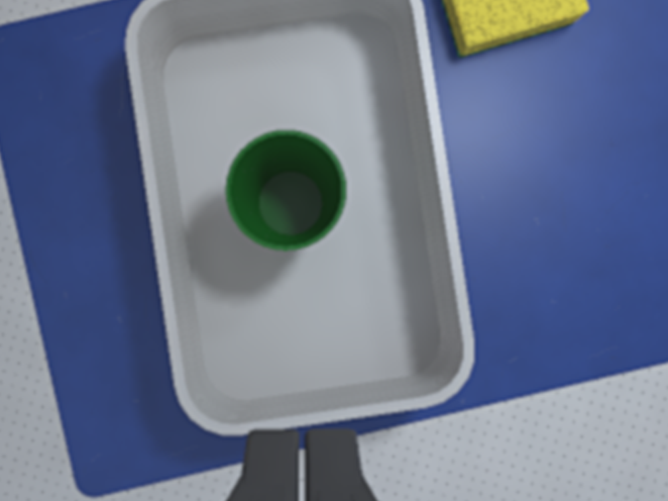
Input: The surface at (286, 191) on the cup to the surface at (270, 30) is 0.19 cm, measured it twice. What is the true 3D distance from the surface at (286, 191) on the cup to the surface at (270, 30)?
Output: Roughly 12.3 cm. The 0.19 cm figure must have the wrong number or unit.
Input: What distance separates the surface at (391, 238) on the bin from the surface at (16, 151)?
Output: ~29.3 cm
